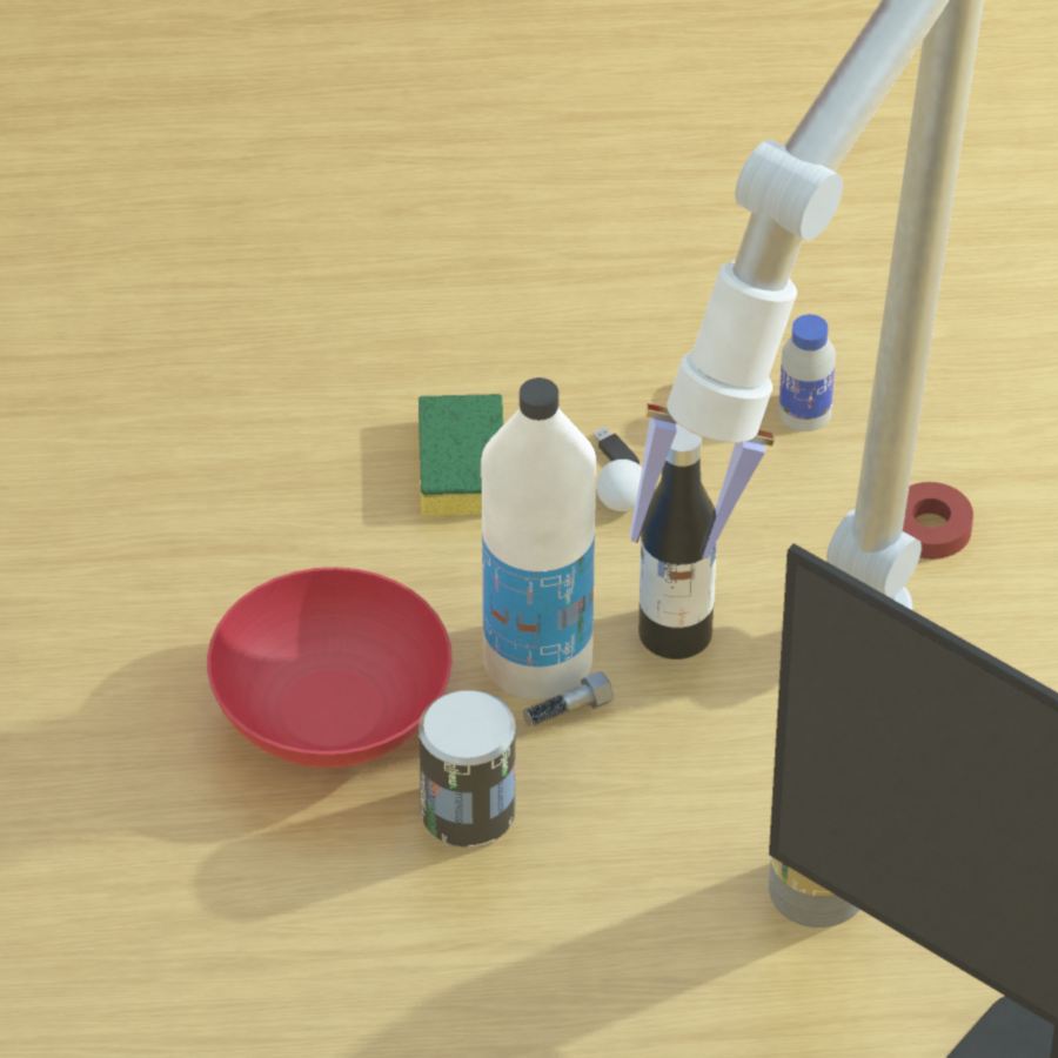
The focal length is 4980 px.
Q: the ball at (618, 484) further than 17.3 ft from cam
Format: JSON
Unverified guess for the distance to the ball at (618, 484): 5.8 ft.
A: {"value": false}
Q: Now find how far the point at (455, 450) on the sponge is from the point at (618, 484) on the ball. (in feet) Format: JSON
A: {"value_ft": 0.5}
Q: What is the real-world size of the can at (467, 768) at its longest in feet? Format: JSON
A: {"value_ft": 0.4}
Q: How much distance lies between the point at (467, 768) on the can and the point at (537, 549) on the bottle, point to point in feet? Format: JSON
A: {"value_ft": 0.6}
